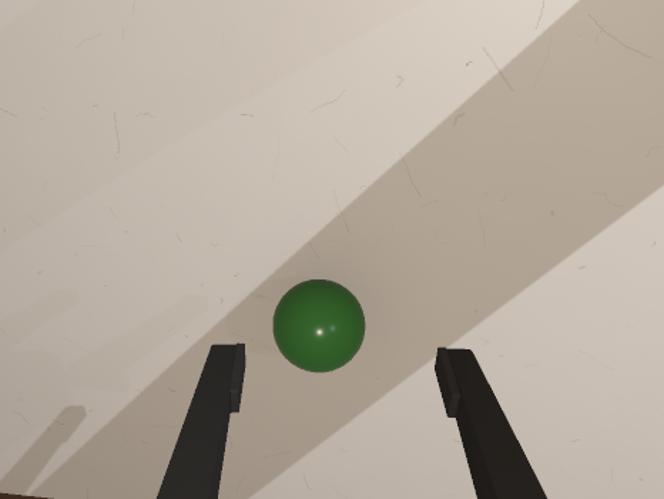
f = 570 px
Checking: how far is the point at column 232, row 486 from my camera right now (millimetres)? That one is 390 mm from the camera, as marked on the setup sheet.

390

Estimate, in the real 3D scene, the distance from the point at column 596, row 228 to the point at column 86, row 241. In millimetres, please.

272

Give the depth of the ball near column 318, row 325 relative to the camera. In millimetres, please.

271

